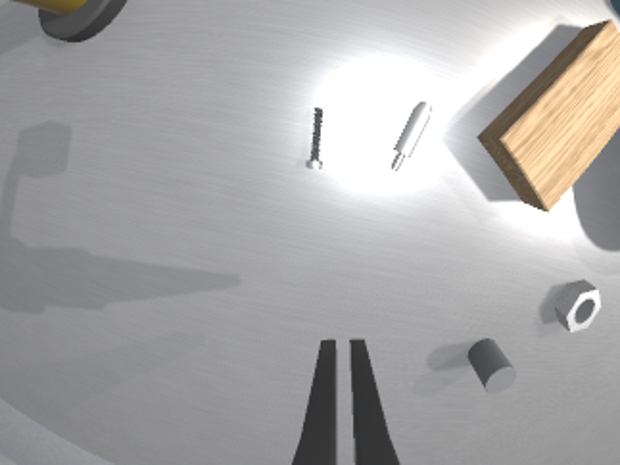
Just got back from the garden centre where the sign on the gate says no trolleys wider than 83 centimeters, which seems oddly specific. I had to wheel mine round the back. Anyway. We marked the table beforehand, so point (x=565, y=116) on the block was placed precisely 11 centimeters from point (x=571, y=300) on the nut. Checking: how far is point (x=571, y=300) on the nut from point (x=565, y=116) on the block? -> I get 11 centimeters.
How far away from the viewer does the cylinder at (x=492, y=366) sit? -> Depth: 14 centimeters.
